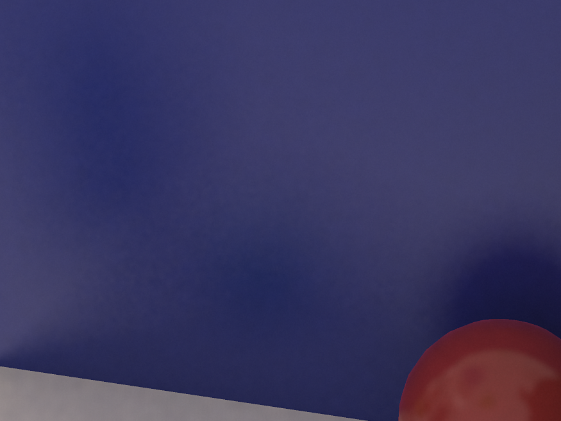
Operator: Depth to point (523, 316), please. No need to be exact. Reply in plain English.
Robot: The depth of point (523, 316) is 38 cm.
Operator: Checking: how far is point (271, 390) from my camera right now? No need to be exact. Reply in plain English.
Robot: The depth of point (271, 390) is 41 cm.
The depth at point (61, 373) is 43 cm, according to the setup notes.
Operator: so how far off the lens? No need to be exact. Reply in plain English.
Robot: Relative to the camera, point (61, 373) sits at a depth of 43 cm.
